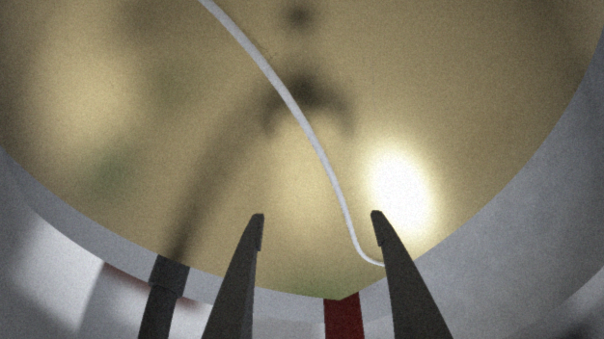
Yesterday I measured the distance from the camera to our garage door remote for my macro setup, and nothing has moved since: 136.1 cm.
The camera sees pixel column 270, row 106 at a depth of 14 cm.
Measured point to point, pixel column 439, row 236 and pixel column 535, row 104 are 21.5 cm apart.
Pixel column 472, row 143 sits 15.7 cm from the camera.
